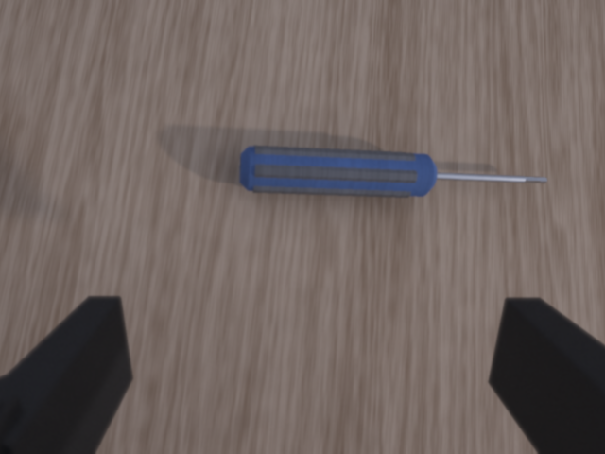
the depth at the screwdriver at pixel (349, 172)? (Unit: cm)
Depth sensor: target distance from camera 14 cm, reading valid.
14 cm

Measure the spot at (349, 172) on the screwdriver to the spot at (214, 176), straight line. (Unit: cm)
Around 4.9 cm

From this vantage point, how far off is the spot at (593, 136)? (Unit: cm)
Around 18.2 cm

